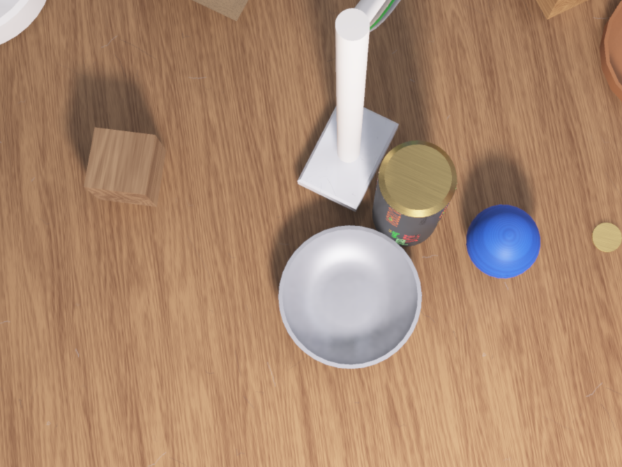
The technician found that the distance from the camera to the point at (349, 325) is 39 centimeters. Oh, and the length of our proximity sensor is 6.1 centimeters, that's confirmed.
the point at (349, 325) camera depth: 39 centimeters.
